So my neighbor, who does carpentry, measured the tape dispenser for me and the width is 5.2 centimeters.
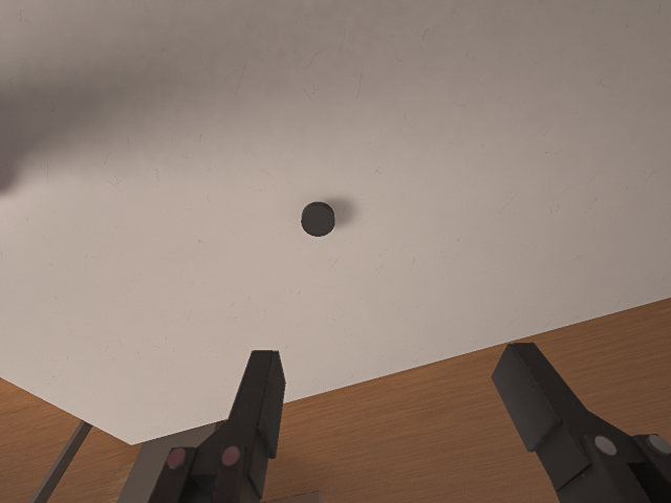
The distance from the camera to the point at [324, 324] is 36.6 centimeters.
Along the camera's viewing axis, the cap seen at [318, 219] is 26.8 centimeters out.
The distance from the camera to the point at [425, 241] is 30.3 centimeters.
